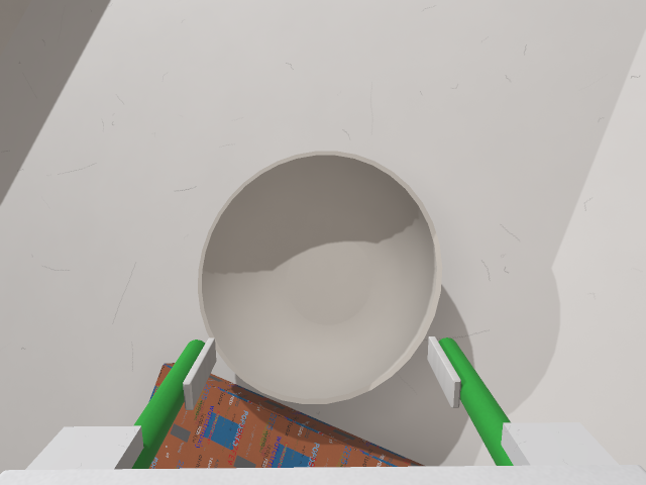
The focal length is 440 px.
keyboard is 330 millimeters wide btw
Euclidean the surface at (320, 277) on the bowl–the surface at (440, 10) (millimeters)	226
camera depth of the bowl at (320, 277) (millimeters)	314
